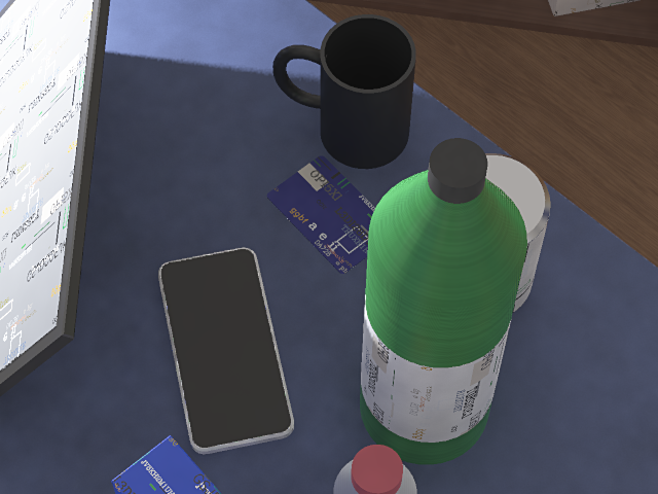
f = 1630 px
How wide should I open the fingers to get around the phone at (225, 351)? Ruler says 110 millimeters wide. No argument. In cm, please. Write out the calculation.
Physical span ≈ 11.0 cm (given)
No estimate is needed, so the answer is 11.0 cm.
